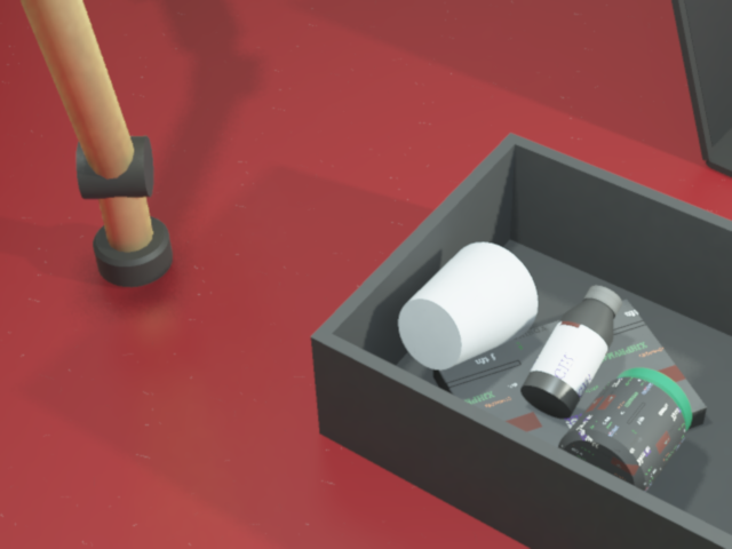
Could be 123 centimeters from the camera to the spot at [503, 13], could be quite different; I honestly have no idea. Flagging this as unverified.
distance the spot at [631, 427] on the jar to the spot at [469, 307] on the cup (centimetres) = 16.5
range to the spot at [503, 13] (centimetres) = 158.8
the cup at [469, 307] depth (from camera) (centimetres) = 110.3
